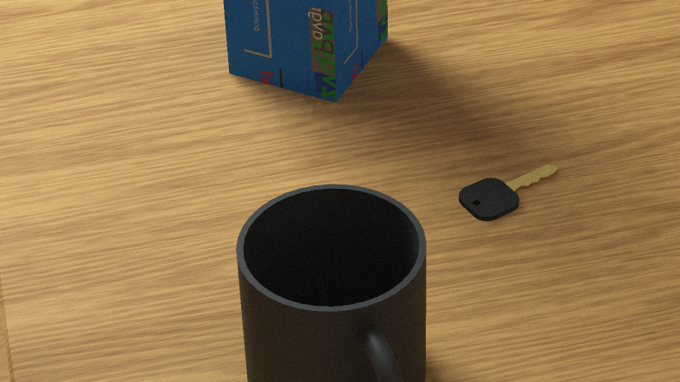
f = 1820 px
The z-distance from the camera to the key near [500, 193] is 36.2 inches.
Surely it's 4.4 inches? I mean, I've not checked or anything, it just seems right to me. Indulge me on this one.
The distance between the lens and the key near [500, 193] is 36.2 inches.
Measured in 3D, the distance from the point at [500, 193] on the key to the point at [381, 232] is 4.9 inches.
